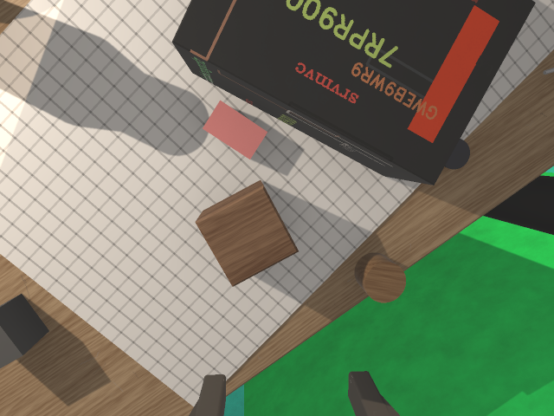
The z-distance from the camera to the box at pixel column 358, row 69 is 7.5 in.
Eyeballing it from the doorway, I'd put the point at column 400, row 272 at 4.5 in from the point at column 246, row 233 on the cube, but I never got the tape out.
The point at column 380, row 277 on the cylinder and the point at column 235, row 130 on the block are 5.6 in apart.
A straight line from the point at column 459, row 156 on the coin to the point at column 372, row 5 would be 5.6 in long.
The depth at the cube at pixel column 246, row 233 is 9 in.
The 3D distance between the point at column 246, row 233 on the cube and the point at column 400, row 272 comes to 4.6 in.
